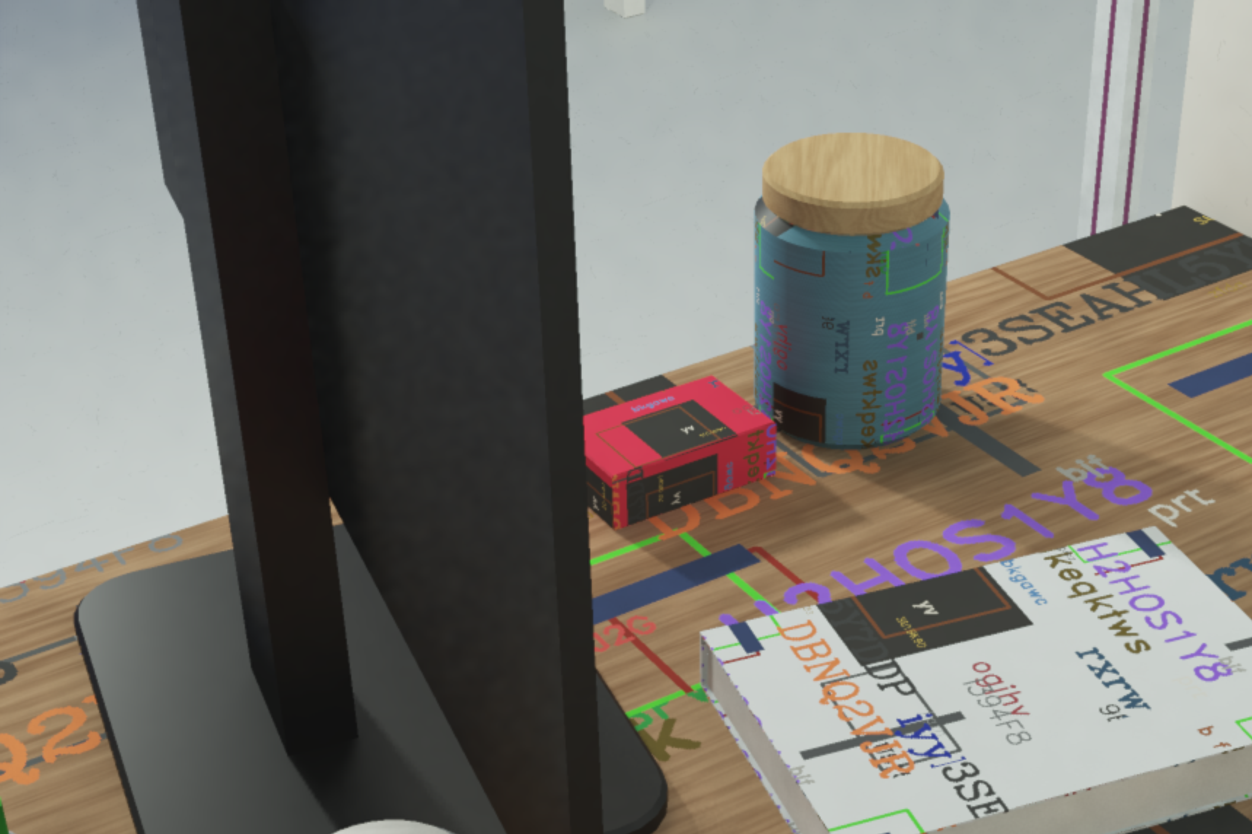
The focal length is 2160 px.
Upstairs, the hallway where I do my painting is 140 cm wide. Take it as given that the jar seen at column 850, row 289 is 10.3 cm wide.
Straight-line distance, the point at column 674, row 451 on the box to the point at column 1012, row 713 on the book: 26.9 cm.
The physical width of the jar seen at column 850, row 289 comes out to 10.3 cm.
